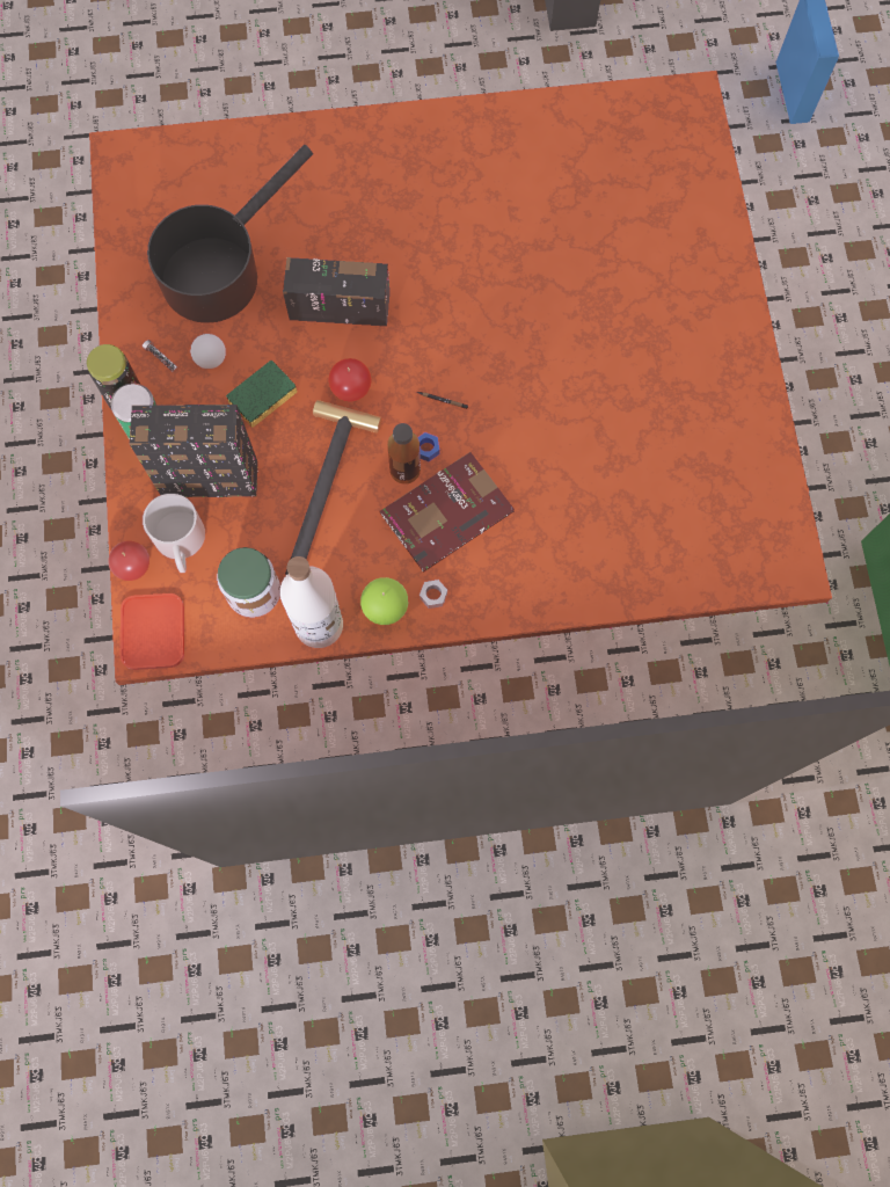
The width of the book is 0.12 m.
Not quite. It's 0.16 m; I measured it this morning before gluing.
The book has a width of 0.16 m.
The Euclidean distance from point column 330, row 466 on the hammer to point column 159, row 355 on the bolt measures 0.47 m.
